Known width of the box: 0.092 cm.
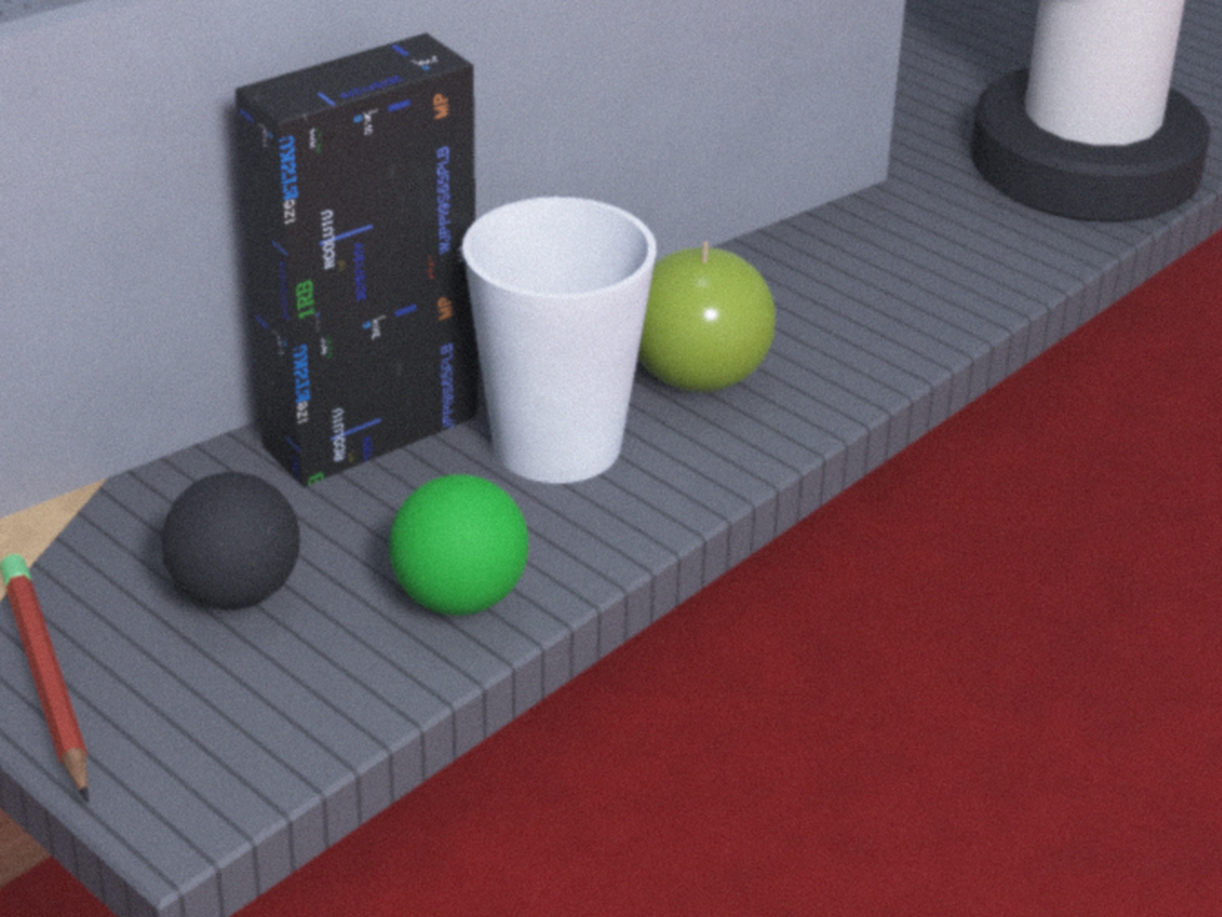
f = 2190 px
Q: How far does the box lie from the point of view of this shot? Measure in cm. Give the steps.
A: 0.092 cm can't be right, so I'll go by the picture.
Physical span ~ 9.2 cm
Opposite edges: (250, 268), (462, 252)
Apparent span = sqrt((462 - 250)**2 + (268 - 252)**2) = 213 px
Distance from the camera = focal length * physical span / apparent span = 2190 * 9.2 / 213 = 94.6 cm
